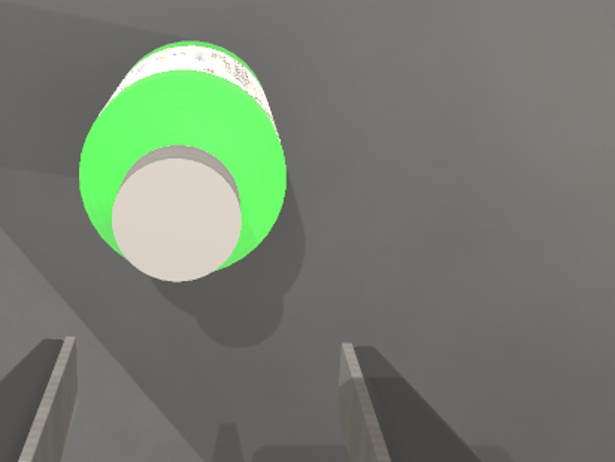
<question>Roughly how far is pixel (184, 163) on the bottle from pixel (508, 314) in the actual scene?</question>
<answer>7 inches</answer>
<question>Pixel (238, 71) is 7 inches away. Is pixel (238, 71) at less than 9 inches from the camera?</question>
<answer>yes</answer>
